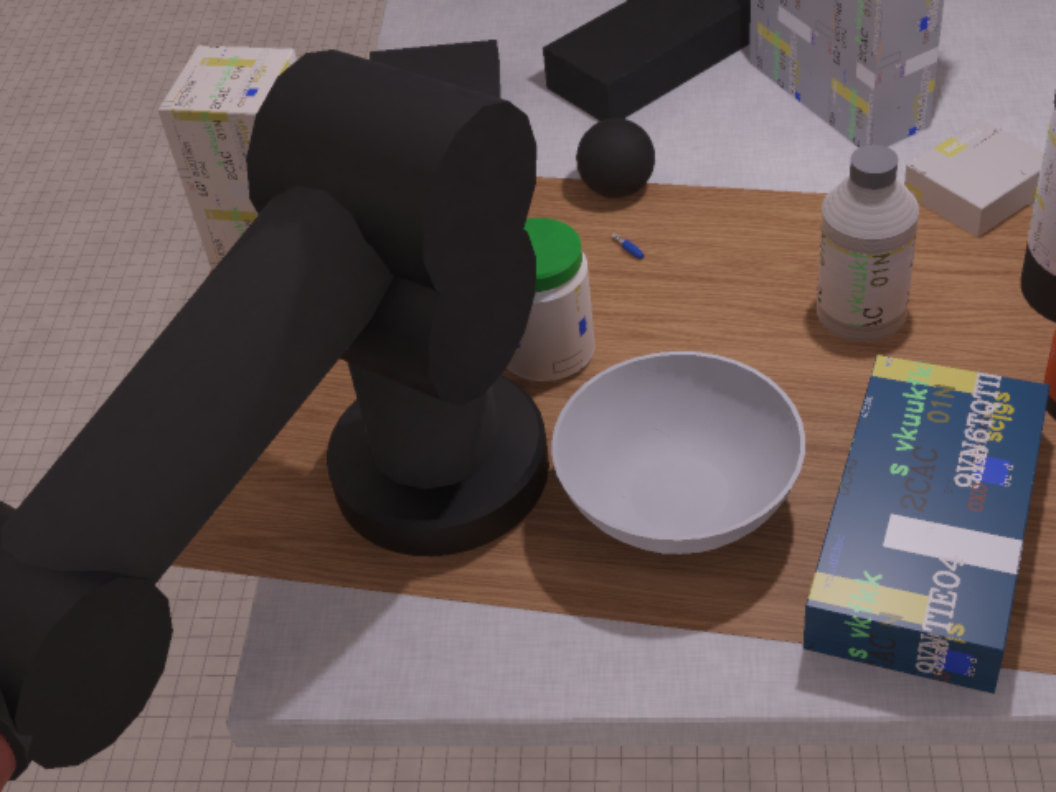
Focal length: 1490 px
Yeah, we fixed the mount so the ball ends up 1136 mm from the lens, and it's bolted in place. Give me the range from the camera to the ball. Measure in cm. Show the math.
Depth = 113.6 cm (as stated)
There's nothing to calculate: the depth is 113.6 cm.
